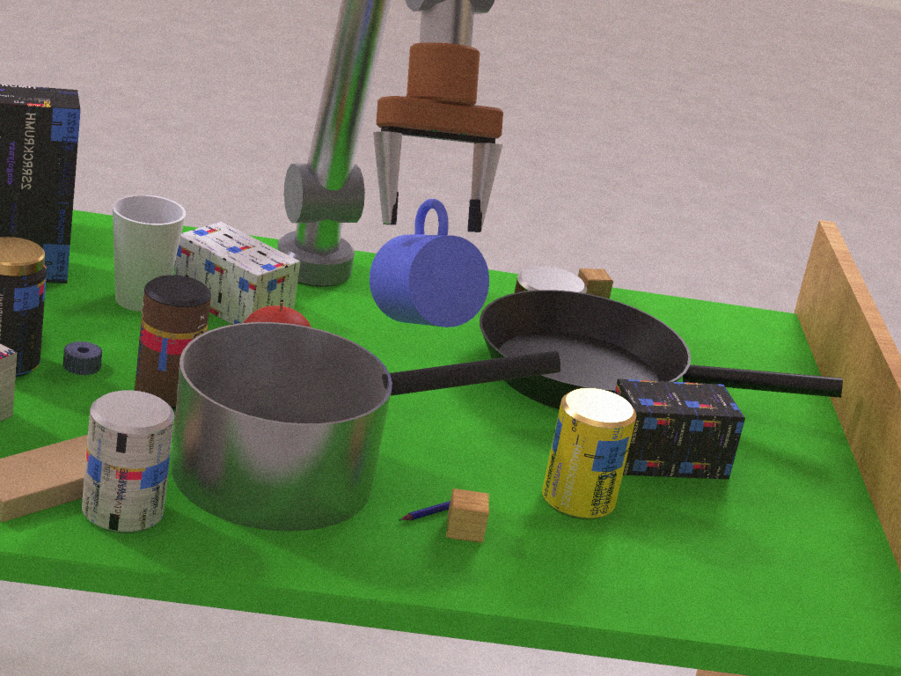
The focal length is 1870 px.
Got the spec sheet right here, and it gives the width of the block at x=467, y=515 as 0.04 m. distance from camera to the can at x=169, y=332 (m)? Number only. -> 1.95
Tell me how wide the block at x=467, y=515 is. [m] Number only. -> 0.04
